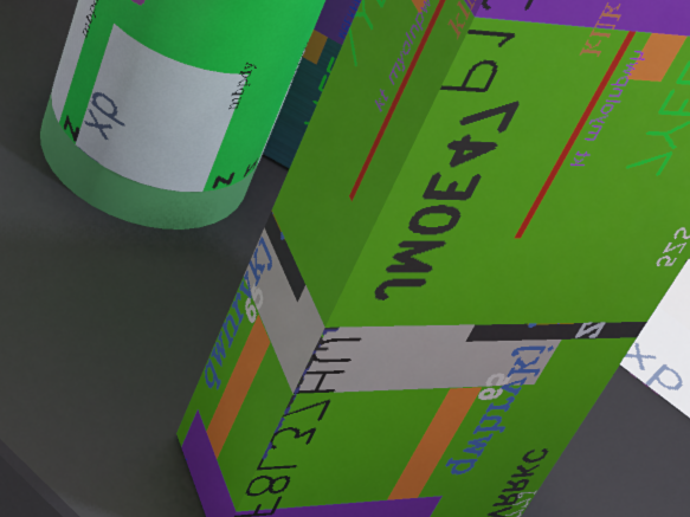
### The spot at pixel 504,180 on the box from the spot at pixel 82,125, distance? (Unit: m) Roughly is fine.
0.17 m

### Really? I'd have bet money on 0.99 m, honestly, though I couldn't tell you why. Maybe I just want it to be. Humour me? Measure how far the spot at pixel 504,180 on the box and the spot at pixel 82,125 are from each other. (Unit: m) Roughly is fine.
0.17 m

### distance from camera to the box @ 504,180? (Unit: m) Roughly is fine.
0.35 m

